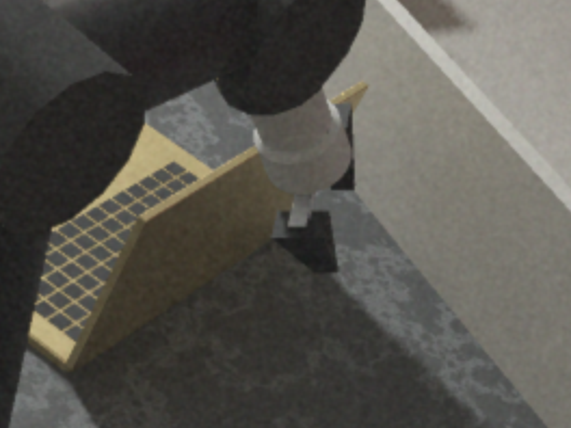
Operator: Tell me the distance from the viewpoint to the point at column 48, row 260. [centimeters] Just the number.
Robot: 174.9
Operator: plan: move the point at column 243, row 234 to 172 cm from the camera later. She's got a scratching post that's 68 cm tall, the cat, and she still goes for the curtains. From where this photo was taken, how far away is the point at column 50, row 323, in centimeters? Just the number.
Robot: 168.9
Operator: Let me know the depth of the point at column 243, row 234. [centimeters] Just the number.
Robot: 177.6
